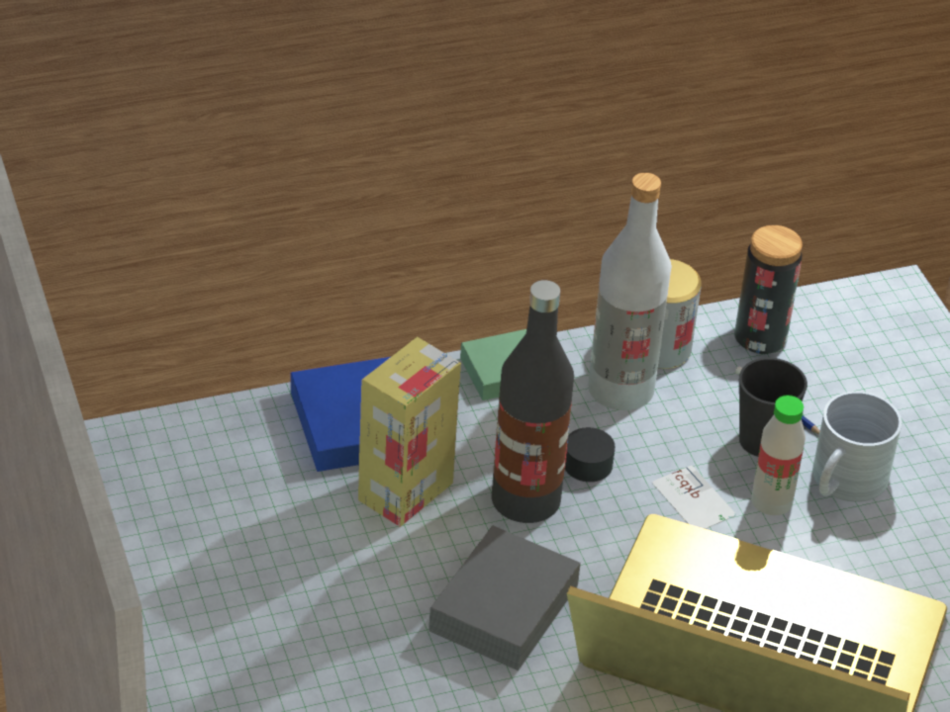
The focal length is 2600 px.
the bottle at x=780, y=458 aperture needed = 0.05 m
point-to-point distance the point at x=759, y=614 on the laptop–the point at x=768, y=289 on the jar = 0.42 m
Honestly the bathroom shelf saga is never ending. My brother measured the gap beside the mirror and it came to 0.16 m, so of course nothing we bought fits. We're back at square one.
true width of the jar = 0.06 m
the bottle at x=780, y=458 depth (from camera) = 2.76 m
